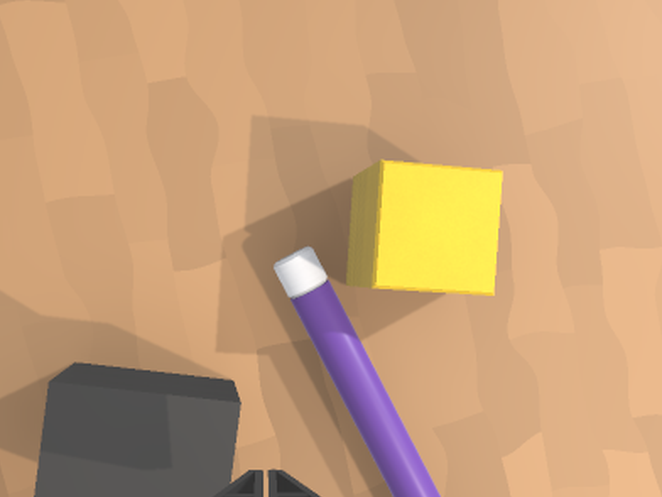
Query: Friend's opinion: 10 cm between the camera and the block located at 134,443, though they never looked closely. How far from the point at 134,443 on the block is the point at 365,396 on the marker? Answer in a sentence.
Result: In the real scene, the point at 365,396 on the marker and the point at 134,443 on the block are separated by 6.7 cm, point to point.
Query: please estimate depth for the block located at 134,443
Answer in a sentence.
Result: Relative to the camera, the block located at 134,443 sits at a depth of 16 cm.
